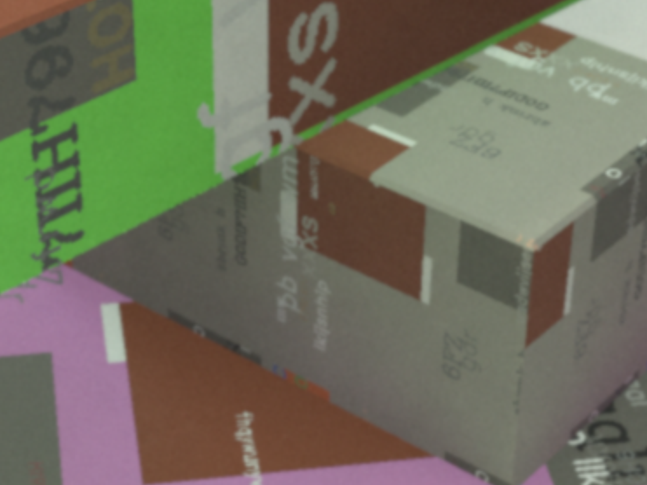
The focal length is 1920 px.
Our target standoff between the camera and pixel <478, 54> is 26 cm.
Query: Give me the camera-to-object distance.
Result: 30 cm
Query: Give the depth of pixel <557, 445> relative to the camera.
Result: 29 cm
